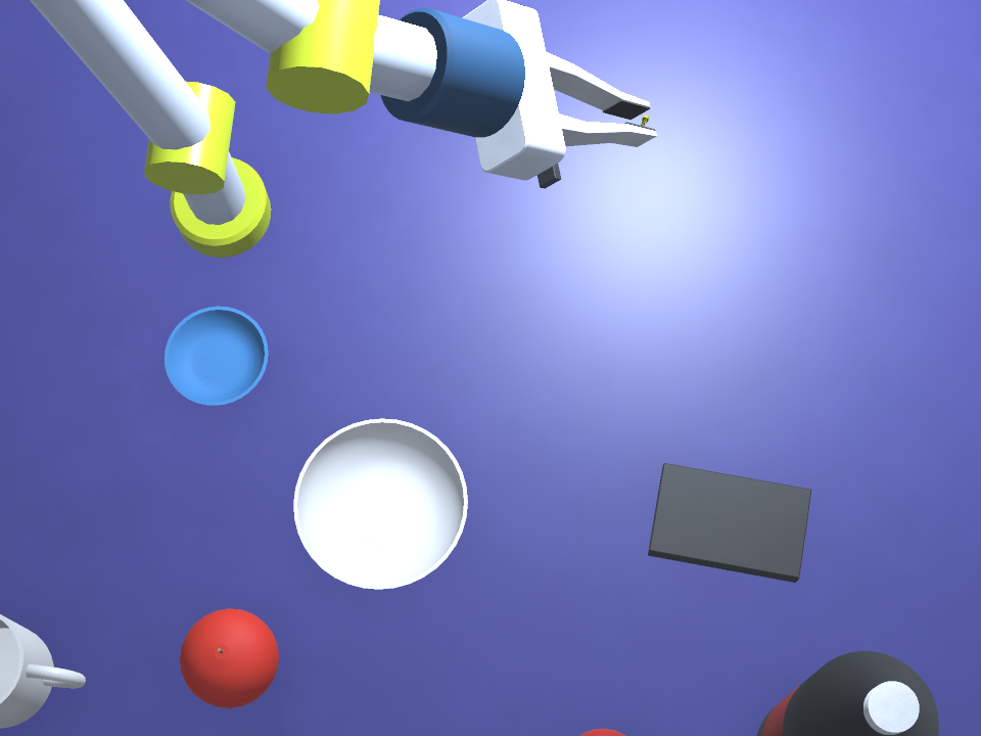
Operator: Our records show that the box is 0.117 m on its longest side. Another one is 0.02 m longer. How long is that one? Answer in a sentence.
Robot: Going by the figure you gave, it's 0.137 m.
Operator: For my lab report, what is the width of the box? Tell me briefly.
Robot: 0.074 m
